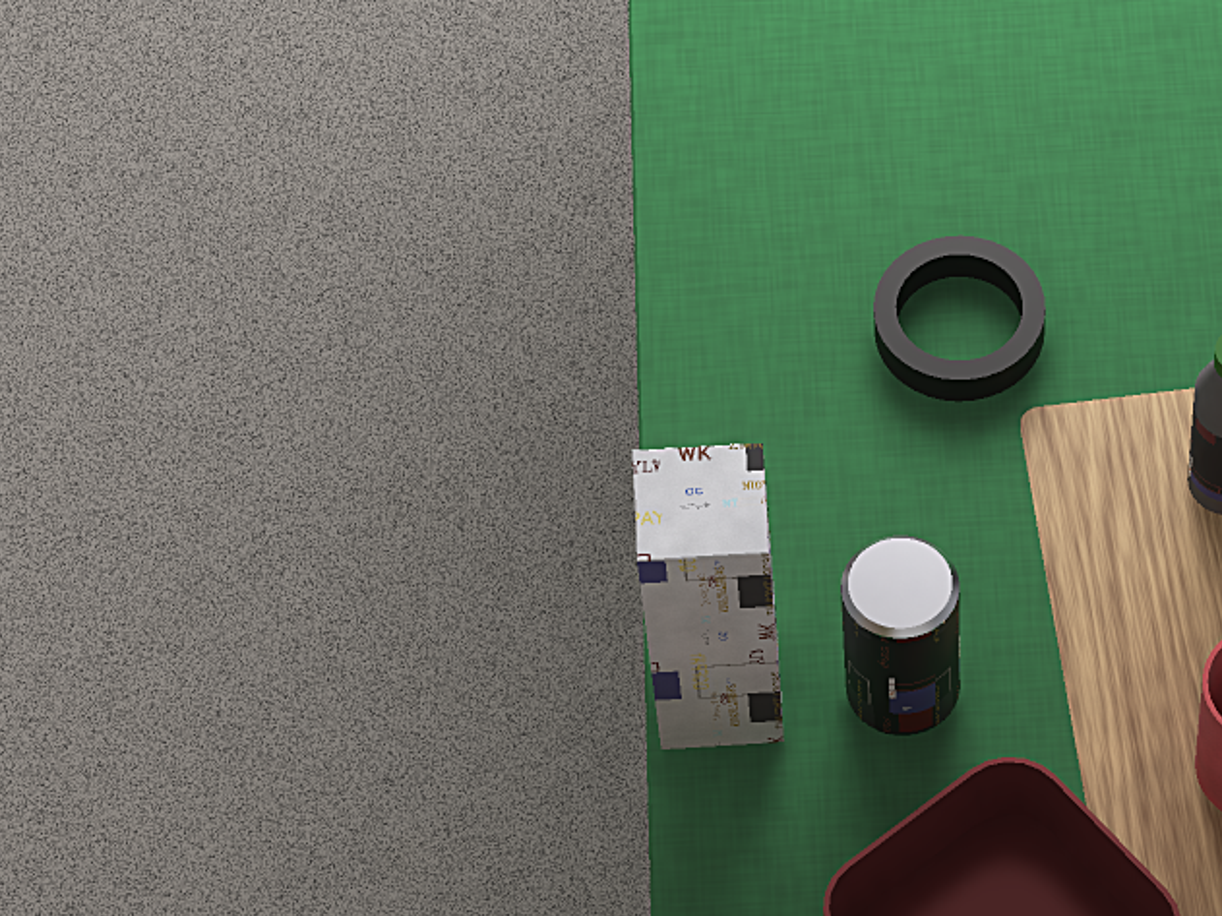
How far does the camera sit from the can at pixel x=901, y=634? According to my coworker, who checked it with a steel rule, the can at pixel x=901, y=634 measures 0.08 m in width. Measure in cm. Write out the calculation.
True span ≈ 8.0 cm (your figure)
Endpoints: (843, 636), (959, 636)
Apparent span = 959 − 843 = 116 px
Focal length ≈ 4560 px
Depth = focal length × true span / apparent span = 4560 × 8.0 / 116 = 314.5 cm
